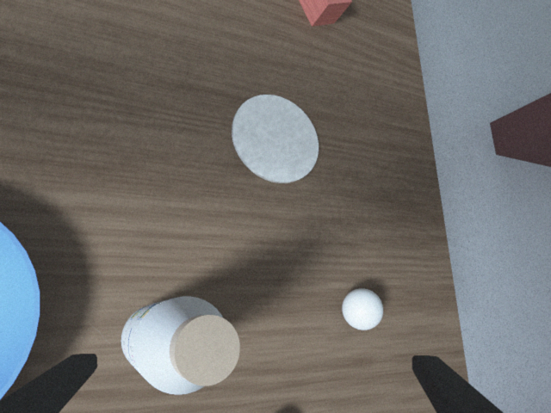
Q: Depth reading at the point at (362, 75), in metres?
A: 0.497 meters
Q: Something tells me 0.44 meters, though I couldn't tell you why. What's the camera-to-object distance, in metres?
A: 0.497 meters
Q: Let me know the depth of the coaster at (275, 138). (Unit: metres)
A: 0.407 meters
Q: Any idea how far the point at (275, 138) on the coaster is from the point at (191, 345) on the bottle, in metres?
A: 0.276 meters
